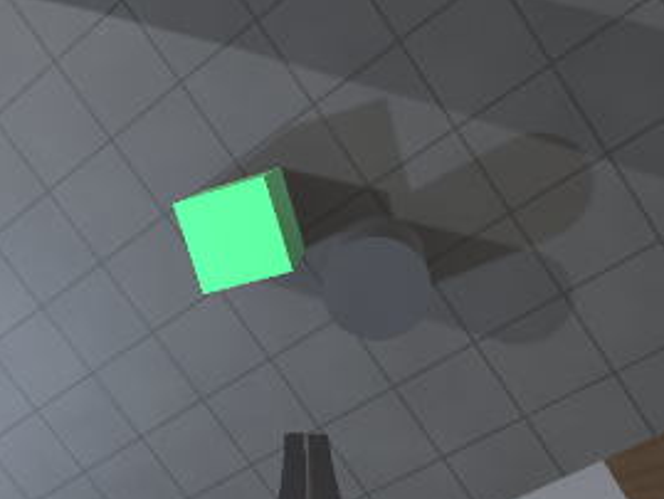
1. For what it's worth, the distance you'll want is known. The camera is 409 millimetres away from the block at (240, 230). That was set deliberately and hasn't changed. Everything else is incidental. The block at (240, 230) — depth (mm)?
409 millimetres.
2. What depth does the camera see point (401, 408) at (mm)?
500 millimetres.
